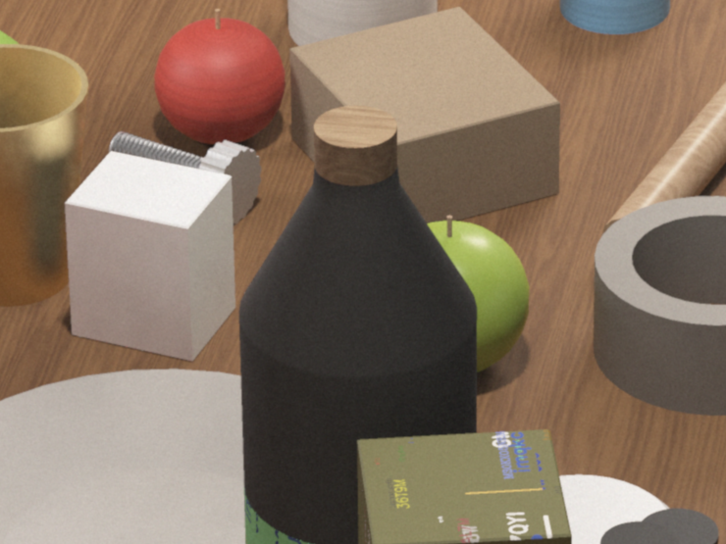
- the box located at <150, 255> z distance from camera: 6.8 ft.
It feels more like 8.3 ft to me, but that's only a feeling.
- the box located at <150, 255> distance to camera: 6.8 ft.
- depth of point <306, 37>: 7.7 ft.
